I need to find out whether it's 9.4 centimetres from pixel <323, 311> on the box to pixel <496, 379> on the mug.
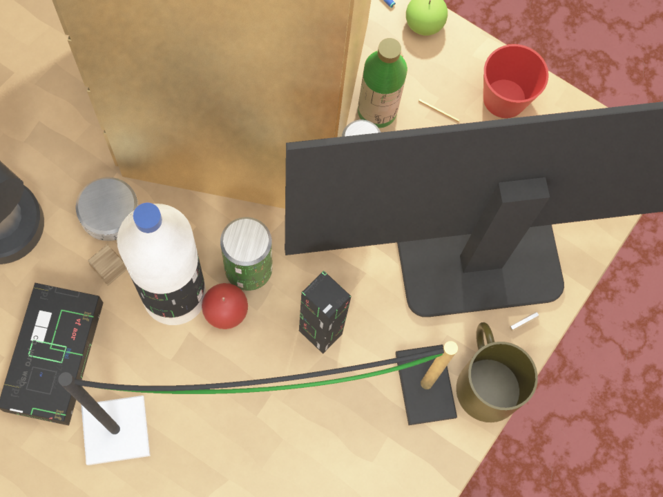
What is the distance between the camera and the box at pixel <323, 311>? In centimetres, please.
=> 122.7 centimeters
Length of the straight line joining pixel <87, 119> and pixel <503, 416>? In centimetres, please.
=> 72 centimeters
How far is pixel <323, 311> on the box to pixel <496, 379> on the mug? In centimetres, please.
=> 30.7 centimeters
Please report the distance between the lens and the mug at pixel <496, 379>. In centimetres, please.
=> 140.2 centimeters
